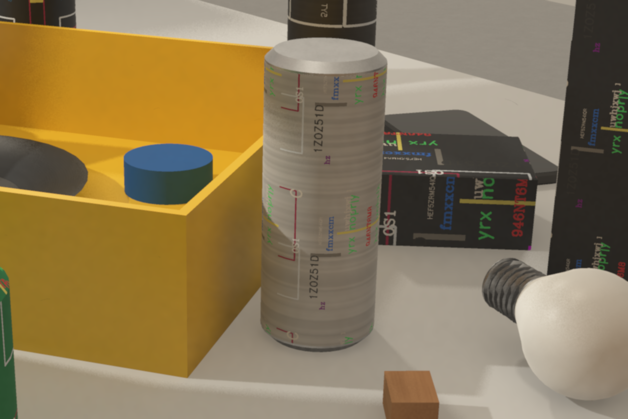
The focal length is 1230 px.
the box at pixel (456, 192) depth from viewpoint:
26.1 inches
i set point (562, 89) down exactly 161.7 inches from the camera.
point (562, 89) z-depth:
161.7 inches
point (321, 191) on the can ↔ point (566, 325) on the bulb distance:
4.3 inches
